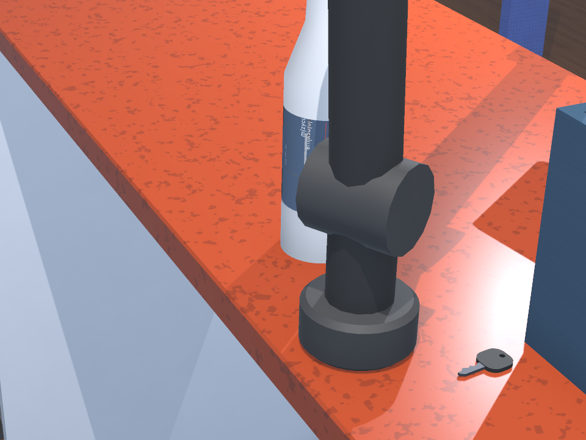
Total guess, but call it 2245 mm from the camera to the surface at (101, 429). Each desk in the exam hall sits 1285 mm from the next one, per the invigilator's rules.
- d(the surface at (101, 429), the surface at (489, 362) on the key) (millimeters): 1171
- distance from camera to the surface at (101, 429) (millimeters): 1841
